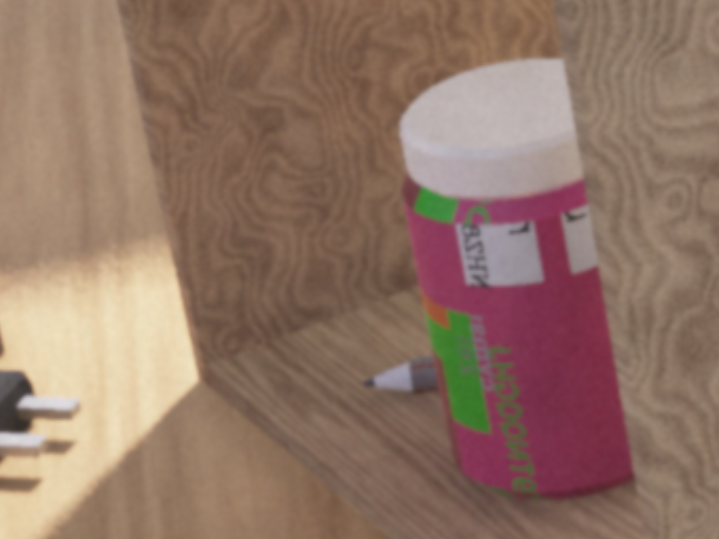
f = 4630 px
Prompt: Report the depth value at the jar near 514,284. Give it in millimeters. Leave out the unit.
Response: 1212

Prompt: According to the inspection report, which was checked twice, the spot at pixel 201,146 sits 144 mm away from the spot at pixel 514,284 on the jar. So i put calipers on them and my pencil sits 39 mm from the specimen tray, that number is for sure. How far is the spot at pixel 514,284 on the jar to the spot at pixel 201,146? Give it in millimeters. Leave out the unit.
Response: 144

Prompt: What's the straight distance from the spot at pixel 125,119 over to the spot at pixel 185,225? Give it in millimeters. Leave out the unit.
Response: 204

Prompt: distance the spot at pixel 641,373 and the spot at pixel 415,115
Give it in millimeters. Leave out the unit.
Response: 171

